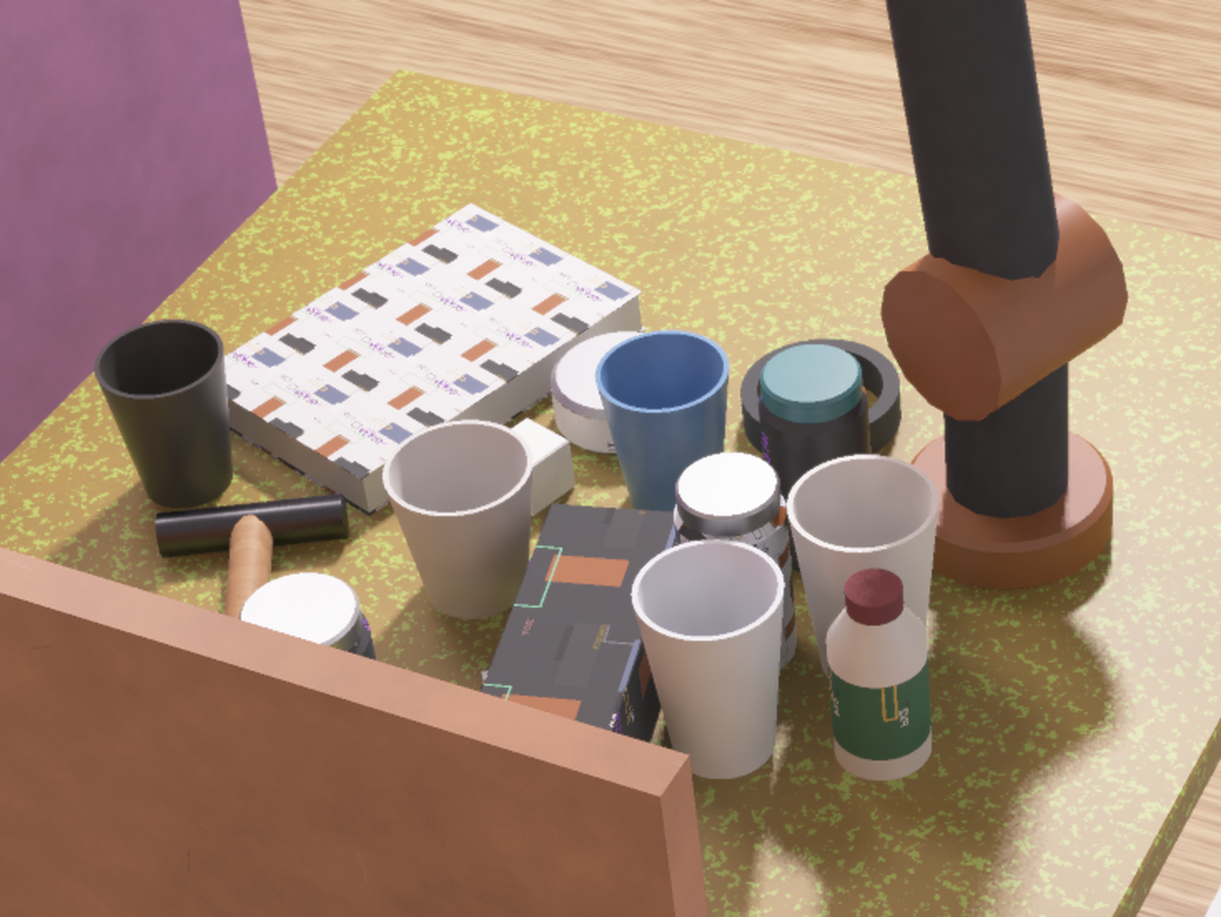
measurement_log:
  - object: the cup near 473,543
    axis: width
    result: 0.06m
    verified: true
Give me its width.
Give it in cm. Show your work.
Real size ≈ 6.0 cm (given)
So the width is 6.0 cm.
